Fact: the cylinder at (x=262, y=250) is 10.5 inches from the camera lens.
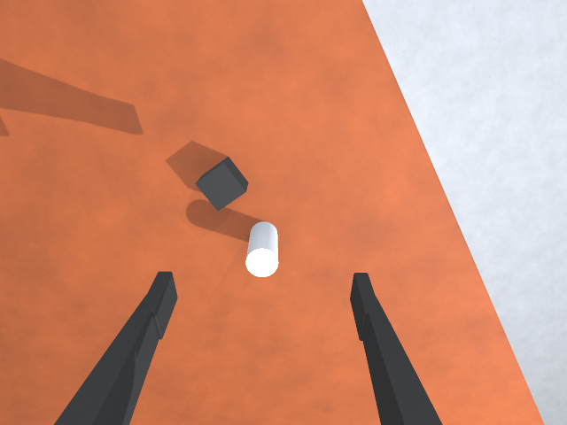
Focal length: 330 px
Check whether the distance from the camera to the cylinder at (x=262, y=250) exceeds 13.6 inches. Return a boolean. false
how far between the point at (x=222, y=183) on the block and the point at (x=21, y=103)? 7.3 inches
